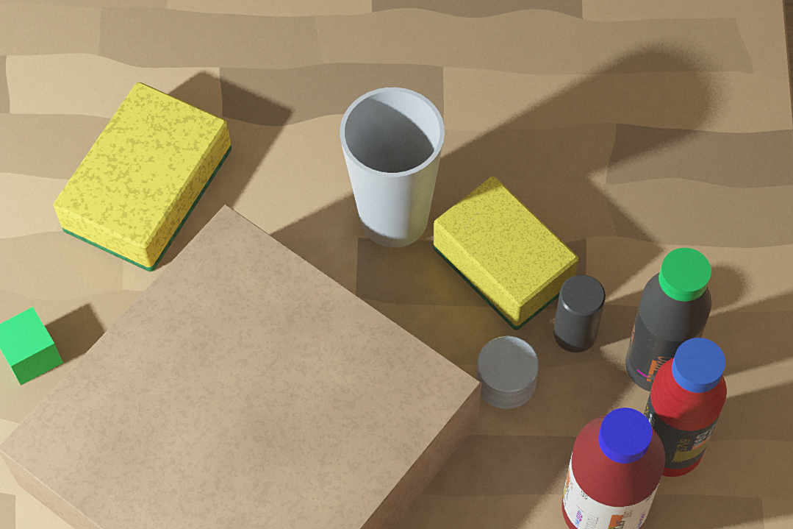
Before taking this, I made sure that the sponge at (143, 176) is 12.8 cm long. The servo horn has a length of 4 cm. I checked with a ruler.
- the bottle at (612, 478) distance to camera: 111 cm
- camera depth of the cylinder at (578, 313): 121.2 cm
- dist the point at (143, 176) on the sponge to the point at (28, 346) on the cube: 15.3 cm
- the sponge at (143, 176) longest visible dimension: 12.8 cm
